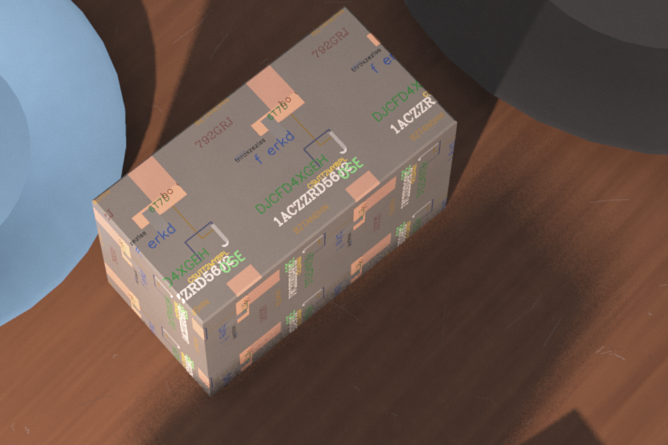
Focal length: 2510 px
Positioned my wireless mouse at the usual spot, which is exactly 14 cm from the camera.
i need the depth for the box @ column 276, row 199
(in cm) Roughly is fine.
90
